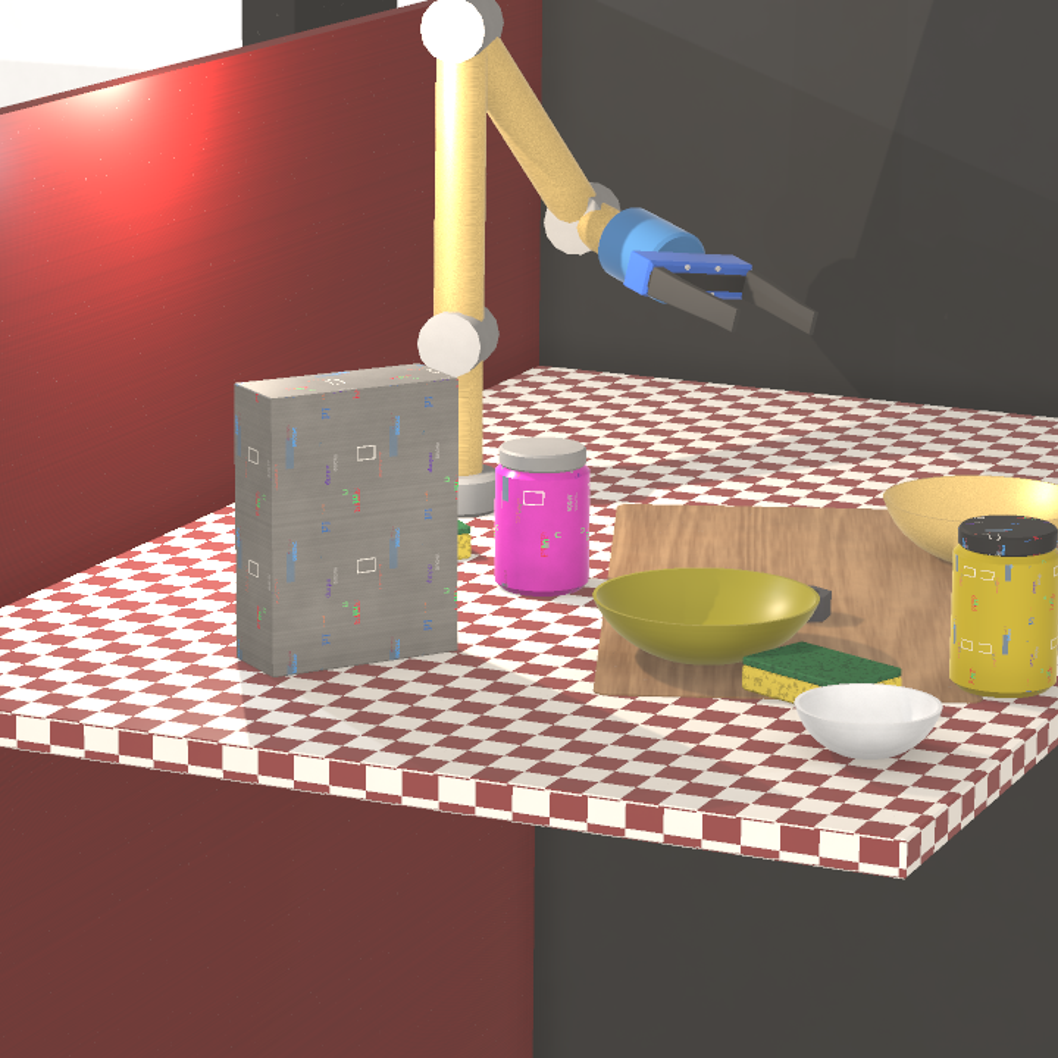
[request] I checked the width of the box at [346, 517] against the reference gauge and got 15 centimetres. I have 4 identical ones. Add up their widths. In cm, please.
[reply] 60 centimetres
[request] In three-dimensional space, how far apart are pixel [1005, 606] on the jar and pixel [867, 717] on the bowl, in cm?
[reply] 13 centimetres
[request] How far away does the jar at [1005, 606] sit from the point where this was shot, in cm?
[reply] 278 centimetres
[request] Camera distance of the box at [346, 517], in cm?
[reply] 284 centimetres
